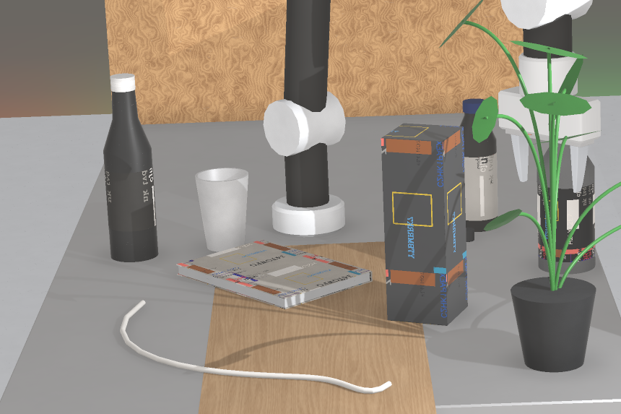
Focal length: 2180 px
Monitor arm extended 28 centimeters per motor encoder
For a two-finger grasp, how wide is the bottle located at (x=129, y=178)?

6 centimeters

